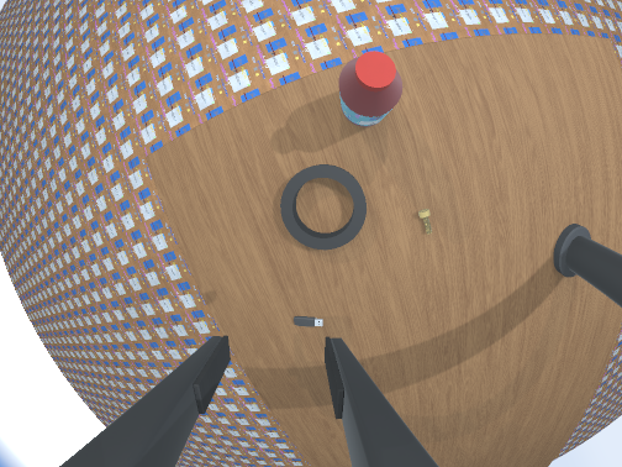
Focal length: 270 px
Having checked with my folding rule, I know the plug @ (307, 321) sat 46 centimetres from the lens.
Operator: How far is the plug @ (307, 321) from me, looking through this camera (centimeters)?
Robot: 46 centimetres.
